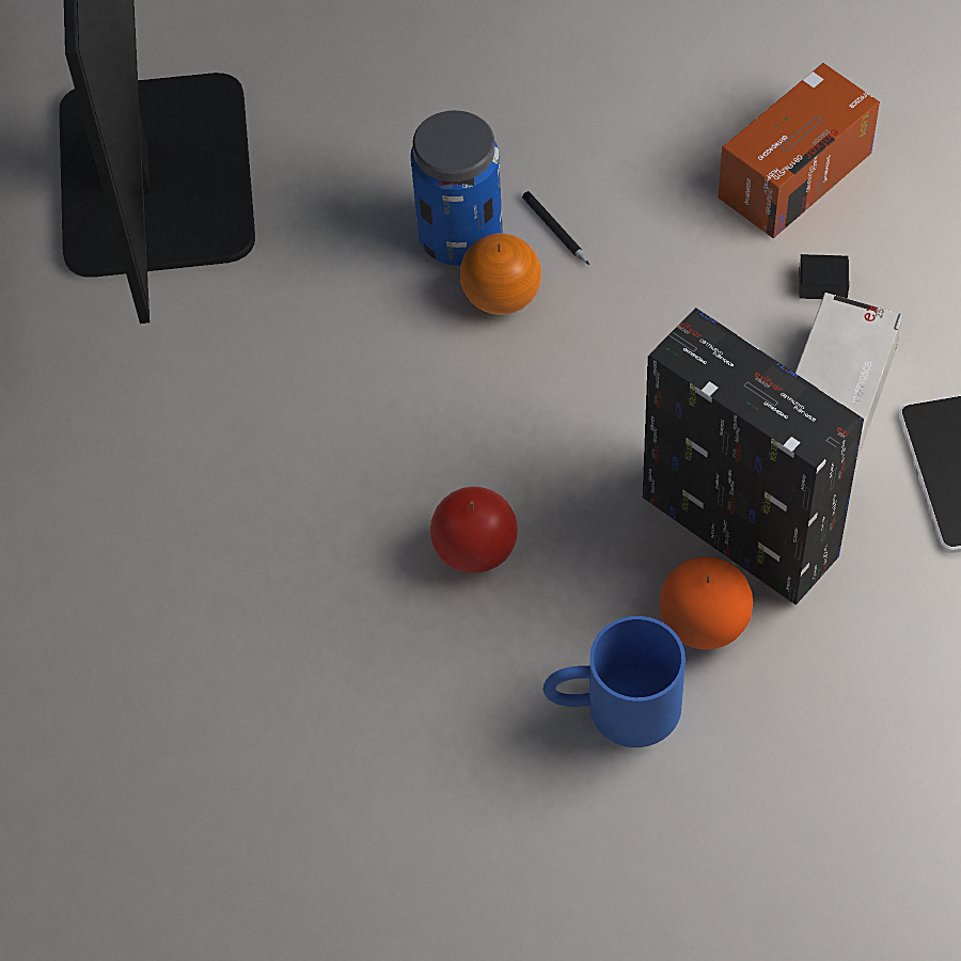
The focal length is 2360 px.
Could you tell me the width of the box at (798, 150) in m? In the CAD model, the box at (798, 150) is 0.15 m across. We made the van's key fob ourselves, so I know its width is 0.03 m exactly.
I'll go with the given 0.15 m.
